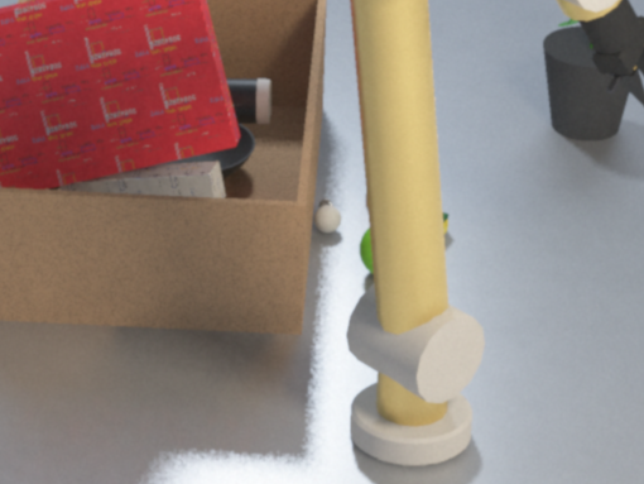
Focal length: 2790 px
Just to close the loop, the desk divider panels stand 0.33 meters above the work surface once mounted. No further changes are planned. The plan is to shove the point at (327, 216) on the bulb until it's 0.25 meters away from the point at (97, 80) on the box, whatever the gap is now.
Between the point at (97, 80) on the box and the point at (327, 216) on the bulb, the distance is 0.36 meters.
